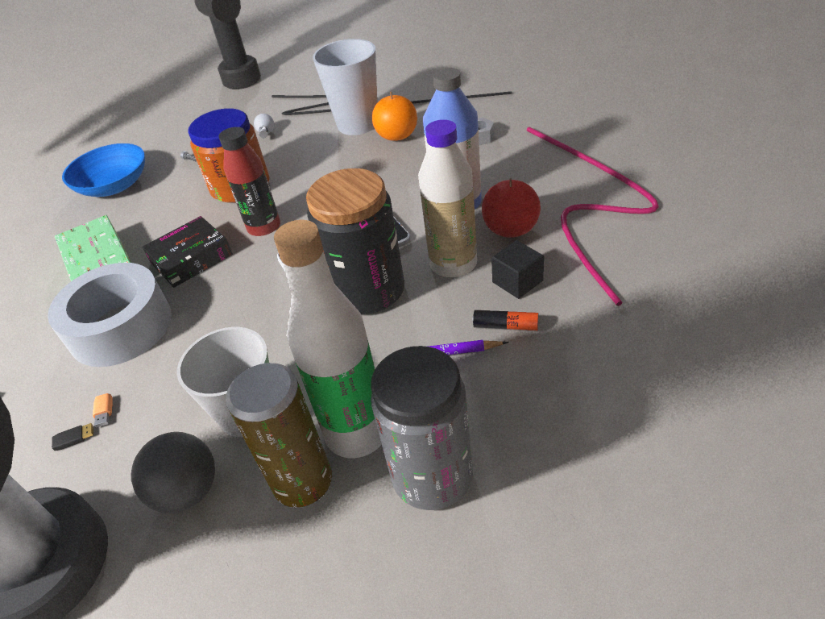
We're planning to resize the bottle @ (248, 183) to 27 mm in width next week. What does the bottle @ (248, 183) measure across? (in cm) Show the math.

Distance from the camera ≈ 77.4 cm
Endpoints: (230, 187), (265, 175)
Span in pixels = √((265 − 230)² + (187 − 175)²) = 37 px
Focal length ≈ 650 px
Actual span = distance from the camera × span in pixels / focal length = 77.4 × 37 / 650 = 4.4 cm
